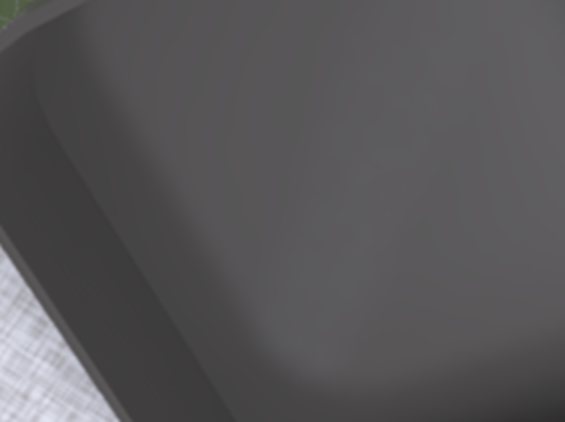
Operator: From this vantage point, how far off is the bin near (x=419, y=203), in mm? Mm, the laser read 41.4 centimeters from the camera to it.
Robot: 414
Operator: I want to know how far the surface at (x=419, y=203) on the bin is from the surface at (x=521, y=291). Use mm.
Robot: 54
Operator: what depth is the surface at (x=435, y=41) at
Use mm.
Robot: 383
